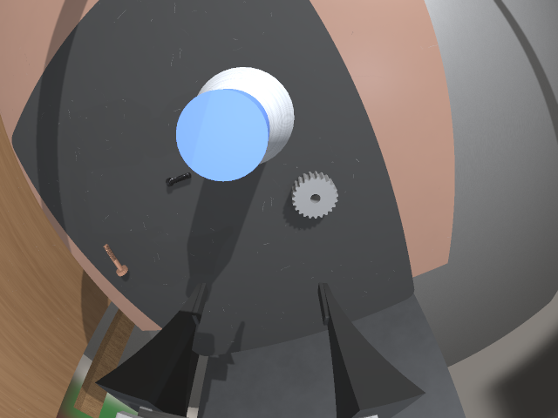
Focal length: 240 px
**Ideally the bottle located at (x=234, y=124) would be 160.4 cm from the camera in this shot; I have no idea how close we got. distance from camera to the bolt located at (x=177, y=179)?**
22.6 cm

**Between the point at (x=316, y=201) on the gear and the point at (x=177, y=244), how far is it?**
17.6 cm

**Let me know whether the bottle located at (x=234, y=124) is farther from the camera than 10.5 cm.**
no

